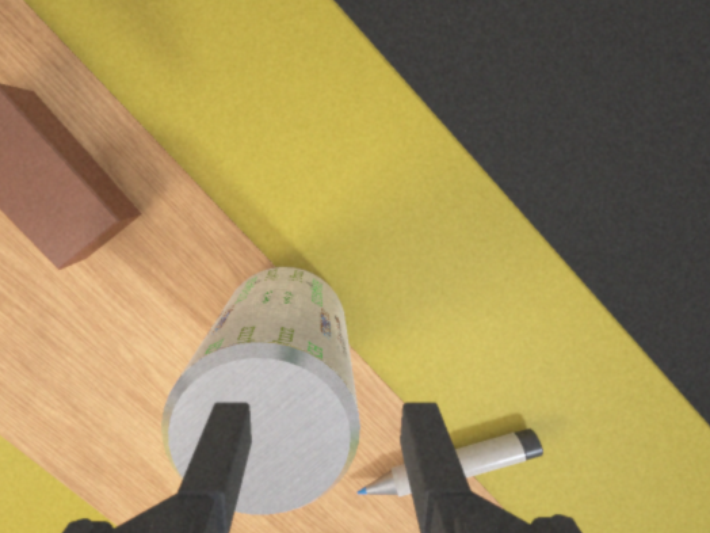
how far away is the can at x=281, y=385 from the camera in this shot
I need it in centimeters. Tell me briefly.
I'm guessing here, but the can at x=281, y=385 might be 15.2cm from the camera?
The can at x=281, y=385 has a depth from the camera of 14.3 cm.

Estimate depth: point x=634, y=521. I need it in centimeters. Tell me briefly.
Relative to the camera, point x=634, y=521 sits at a depth of 32.1 cm.

